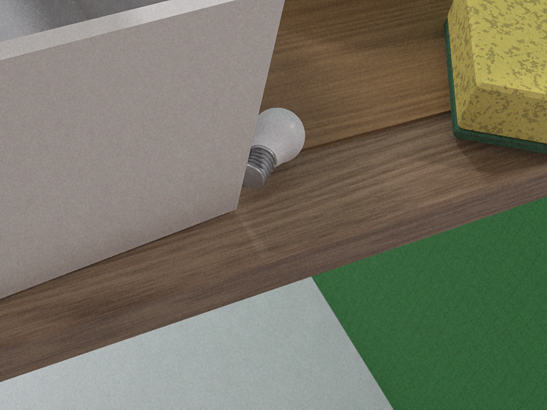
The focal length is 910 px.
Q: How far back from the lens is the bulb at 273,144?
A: 39.9 centimeters
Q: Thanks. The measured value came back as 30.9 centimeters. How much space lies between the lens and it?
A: 30.9 centimeters
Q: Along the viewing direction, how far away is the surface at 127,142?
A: 24.9 centimeters
